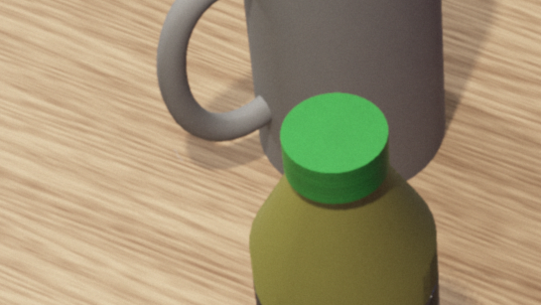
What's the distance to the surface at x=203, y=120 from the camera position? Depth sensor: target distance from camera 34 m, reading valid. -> About 33.7 in, going by the photo. Is 34 m a typo?
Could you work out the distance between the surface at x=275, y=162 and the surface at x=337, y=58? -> 2.8 in
